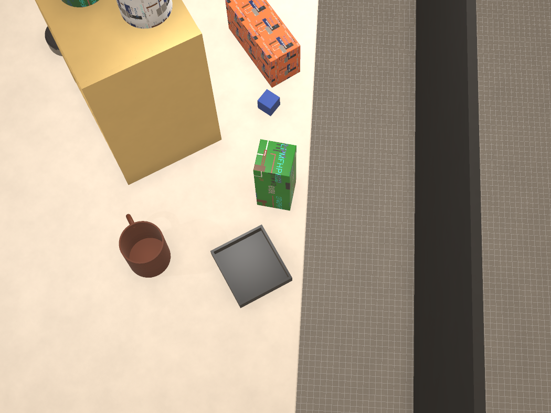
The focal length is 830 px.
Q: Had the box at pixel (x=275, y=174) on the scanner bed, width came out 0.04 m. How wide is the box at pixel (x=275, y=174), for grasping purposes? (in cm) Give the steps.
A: Actual size = 4.0 cm (your figure)
So the width is 4.0 cm.
